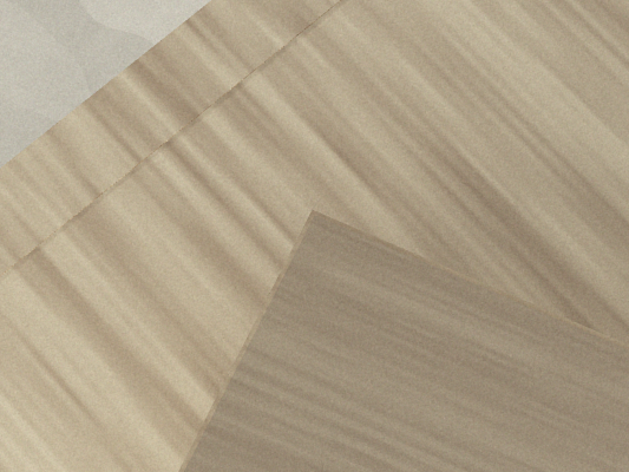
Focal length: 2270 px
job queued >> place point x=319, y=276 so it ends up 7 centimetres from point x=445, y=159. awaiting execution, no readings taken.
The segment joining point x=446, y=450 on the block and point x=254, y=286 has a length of 7.3 centimetres.
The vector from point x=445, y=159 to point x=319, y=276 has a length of 6.3 centimetres.
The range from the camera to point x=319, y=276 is 37 centimetres.
